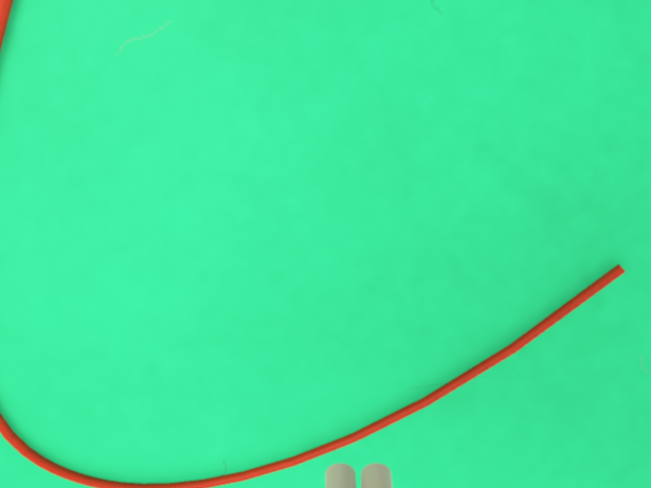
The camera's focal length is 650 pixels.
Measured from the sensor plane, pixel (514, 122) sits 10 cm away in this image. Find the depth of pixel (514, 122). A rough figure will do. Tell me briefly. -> Based on your figure, 10 cm.
